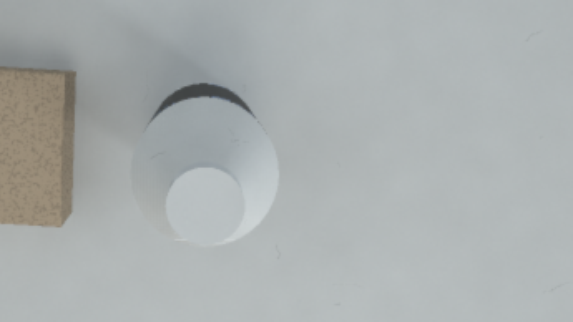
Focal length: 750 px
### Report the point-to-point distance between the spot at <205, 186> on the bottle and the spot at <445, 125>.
27 centimetres.

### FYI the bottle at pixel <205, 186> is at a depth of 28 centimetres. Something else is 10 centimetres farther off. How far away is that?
38 centimetres.

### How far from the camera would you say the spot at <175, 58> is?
48.5 centimetres.

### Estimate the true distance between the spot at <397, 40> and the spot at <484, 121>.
8 centimetres.

